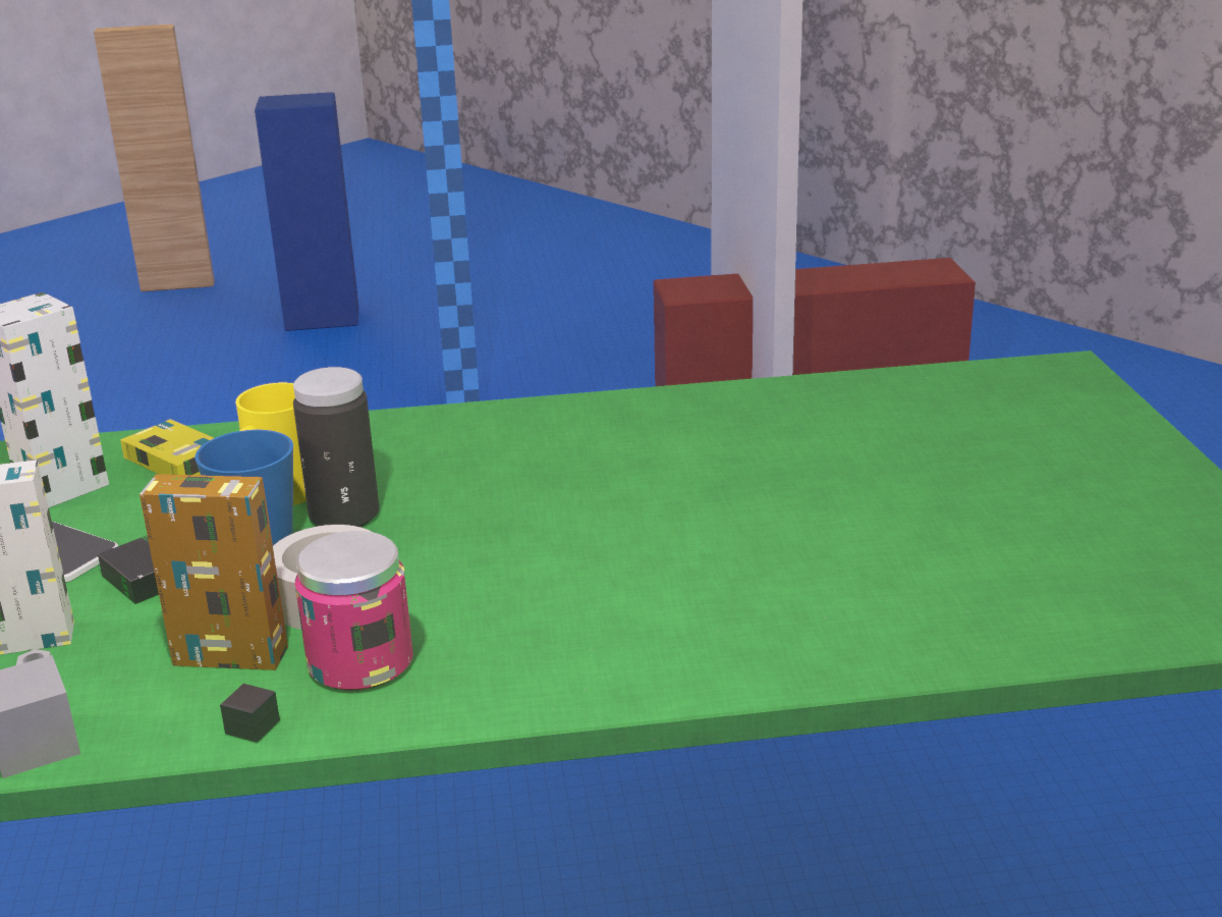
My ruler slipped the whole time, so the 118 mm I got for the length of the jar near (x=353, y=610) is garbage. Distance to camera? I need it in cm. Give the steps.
Real size ≈ 12.8 cm
Edge pixels: (343, 532), (363, 689)
Size in pixels = sqrt((363 - 343)^2 + (689 - 532)^2) = 158 px
Focal length ≈ 1500 px
Depth = focal length * real size / size in pixels = 1500 * 12.8 / 158 = 121.5 cm
